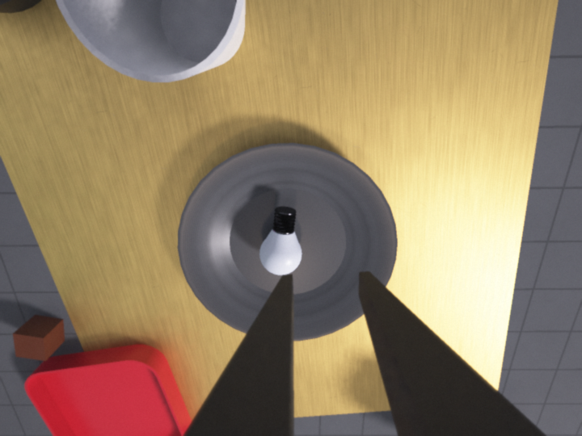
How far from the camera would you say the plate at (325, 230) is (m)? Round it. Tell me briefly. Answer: Around 0.27 meters.
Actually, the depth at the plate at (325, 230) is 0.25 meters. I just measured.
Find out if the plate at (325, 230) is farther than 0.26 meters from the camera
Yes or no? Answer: no
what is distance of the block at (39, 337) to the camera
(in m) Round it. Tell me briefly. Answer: 0.26 meters from the camera.
